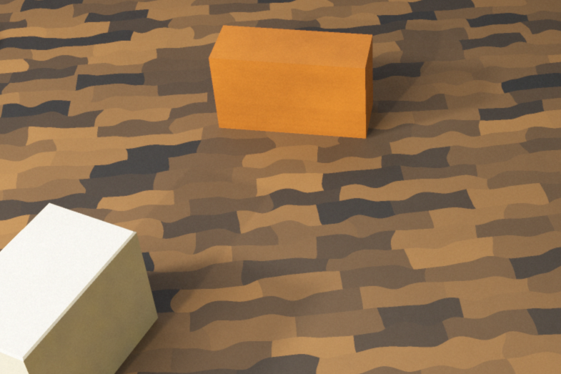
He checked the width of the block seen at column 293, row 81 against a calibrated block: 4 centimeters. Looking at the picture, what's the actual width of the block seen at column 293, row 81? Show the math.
Actual size = 4.0 cm, as given
There's nothing to calculate: the width is 4.0 cm.
